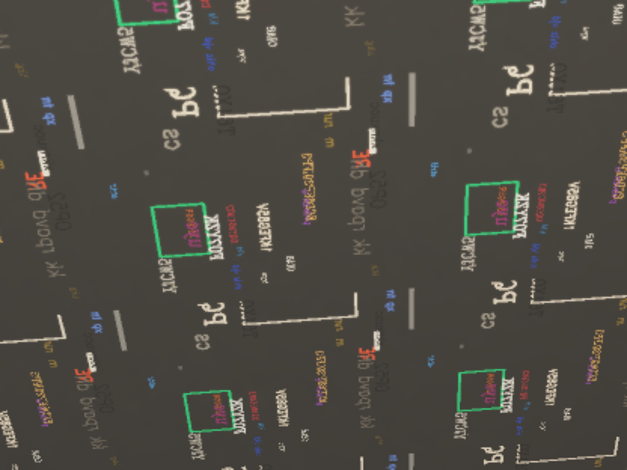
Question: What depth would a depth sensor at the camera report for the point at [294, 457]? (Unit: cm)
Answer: 38

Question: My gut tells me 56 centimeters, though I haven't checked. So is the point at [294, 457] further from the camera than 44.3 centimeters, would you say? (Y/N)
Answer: N

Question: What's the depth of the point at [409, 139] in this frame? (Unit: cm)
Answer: 30.2

